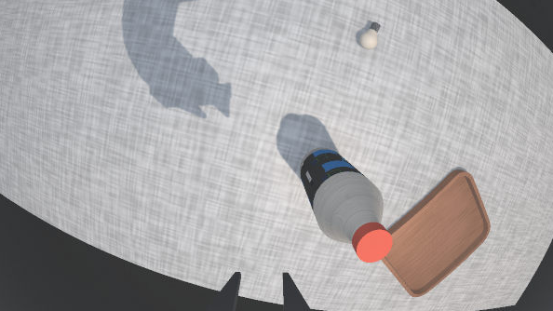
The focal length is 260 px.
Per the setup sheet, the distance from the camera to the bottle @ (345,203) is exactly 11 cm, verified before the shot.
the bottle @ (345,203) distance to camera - 11 cm
